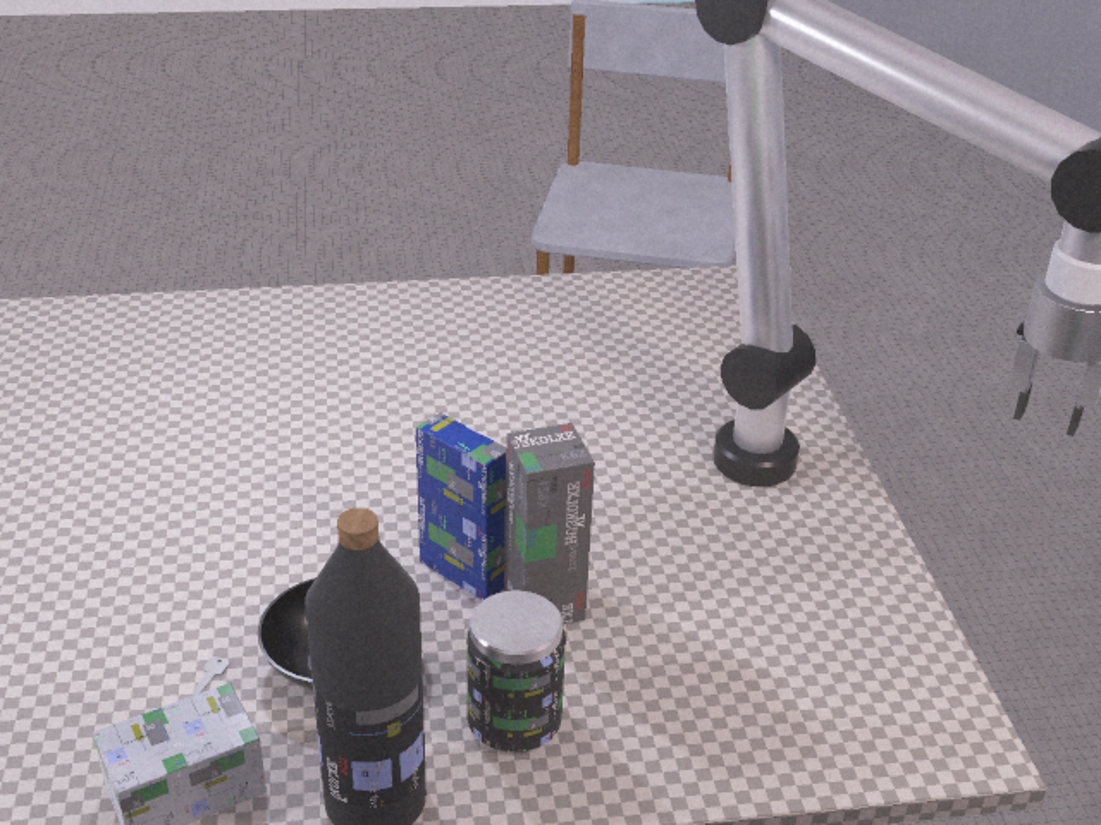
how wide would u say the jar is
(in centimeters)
8 cm
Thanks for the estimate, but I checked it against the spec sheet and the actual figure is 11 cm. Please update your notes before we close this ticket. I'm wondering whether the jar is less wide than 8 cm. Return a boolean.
False
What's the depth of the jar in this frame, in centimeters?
156 cm
